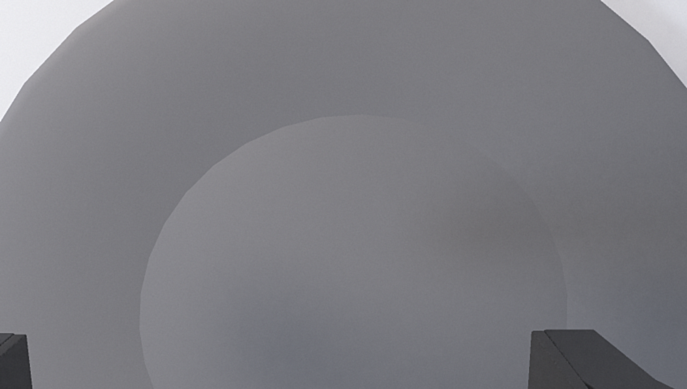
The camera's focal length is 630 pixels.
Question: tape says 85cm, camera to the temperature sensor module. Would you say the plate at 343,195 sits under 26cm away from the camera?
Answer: yes

